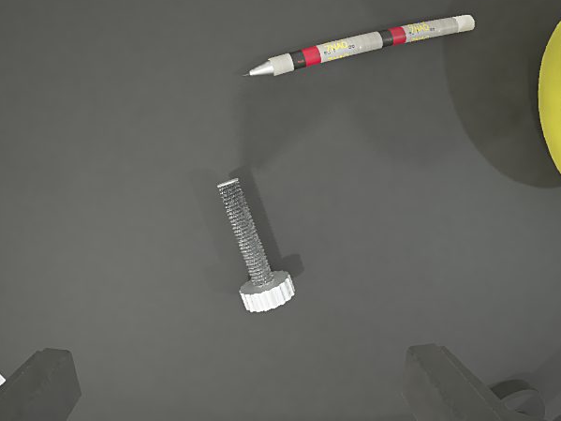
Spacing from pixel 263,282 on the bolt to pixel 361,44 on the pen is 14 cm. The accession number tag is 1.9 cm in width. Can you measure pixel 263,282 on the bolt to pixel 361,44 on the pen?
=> 14 cm
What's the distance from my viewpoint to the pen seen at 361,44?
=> 19.9 cm
